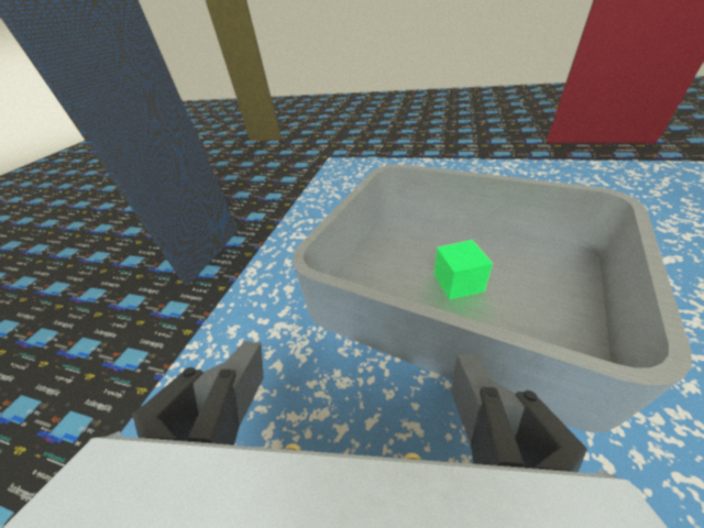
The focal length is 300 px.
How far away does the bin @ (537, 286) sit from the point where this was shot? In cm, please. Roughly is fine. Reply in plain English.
The range from the camera to the bin @ (537, 286) is 24 centimeters.
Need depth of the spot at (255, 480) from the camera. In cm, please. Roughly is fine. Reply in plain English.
In camera coordinates, the spot at (255, 480) has a depth of 7 centimeters.
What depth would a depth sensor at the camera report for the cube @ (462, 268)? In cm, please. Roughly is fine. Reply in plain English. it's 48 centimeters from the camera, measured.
The depth of the cube @ (462, 268) is 48 centimeters.
